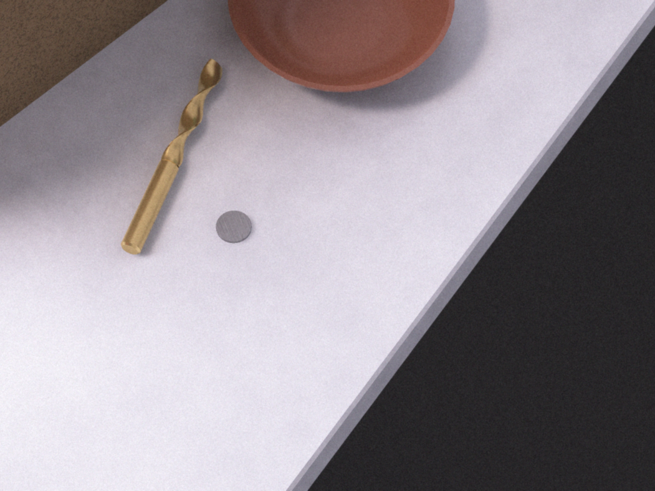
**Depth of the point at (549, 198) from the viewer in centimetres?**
Around 222 cm.

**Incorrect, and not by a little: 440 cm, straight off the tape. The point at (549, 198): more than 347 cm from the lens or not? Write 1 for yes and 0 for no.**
1

